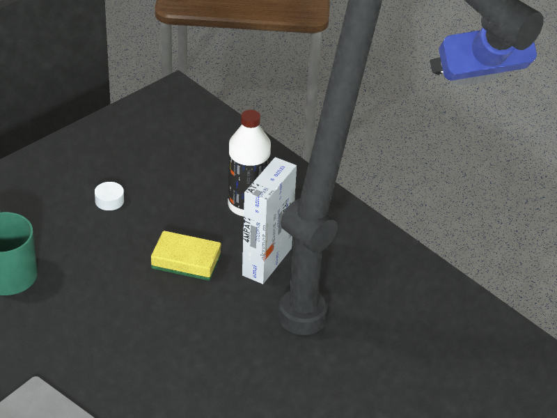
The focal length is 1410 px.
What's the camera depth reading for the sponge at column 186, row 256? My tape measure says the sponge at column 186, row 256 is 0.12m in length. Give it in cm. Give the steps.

Physical span: about 12.0 cm, as given
Opposite edges: (154, 248), (217, 262)
Span in pixels = sqrt((217 - 154)^2 + (262 - 248)^2) = 65 px
Depth = focal length * physical span / span in pixels = 1410 * 12.0 / 65 = 260.3 cm
